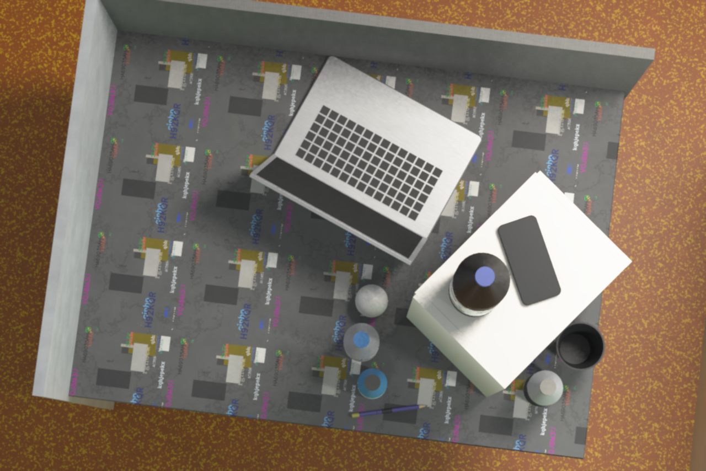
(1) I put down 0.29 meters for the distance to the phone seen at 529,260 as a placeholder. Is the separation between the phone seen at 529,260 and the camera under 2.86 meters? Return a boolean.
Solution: false
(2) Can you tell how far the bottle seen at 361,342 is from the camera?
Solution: about 4.13 meters
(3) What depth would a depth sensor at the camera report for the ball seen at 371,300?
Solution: about 4.25 meters
